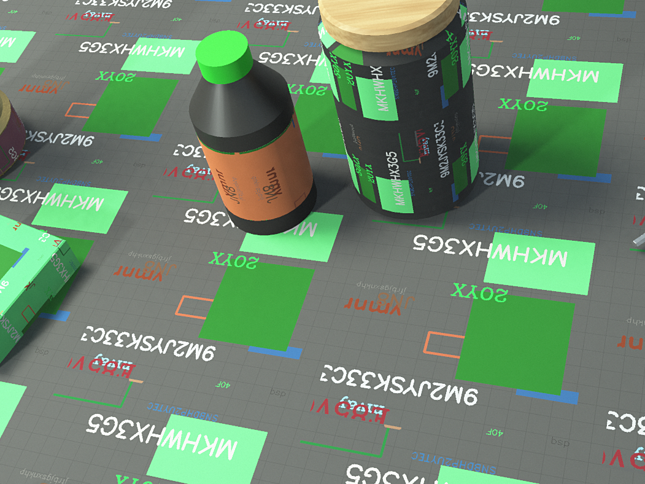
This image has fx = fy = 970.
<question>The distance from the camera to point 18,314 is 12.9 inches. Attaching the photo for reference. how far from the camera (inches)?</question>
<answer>The depth of point 18,314 is 12.9 inches.</answer>
